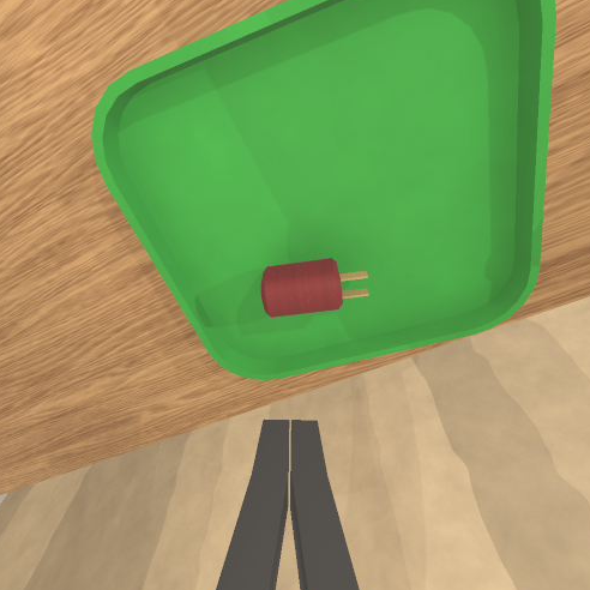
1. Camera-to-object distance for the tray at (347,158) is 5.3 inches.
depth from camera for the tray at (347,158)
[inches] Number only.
5.3
